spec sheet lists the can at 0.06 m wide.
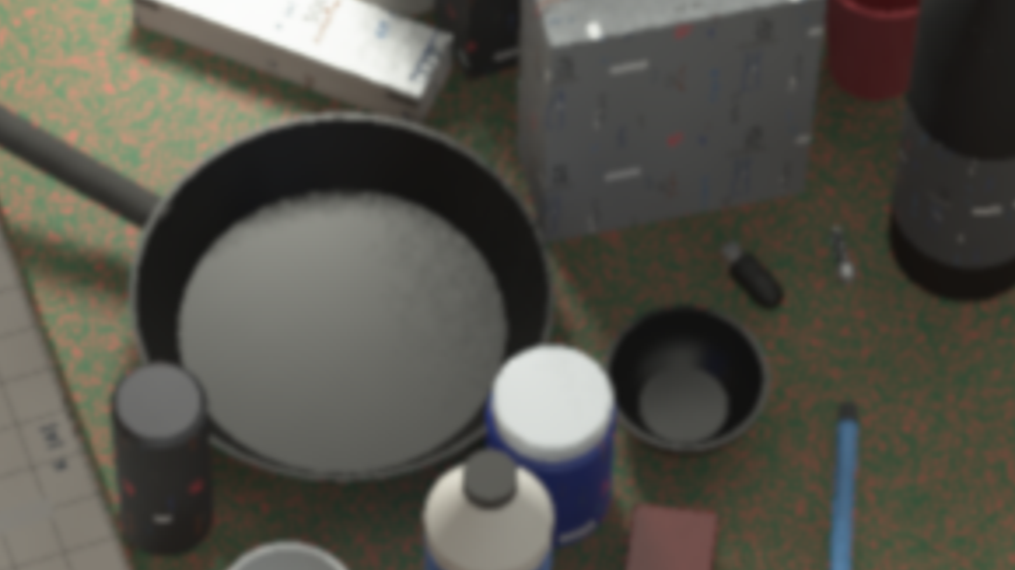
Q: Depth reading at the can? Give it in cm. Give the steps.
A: Physical span ≈ 6.0 cm (as stated)
Endpoints: (116, 462), (207, 457)
Span in the image = sqrt((207 - 116)^2 + (462 - 457)^2) = 91 px
Focal length ≈ 5830 px
Depth = focal length * physical span / span in the image = 5830 * 6.0 / 91 = 384.4 cm
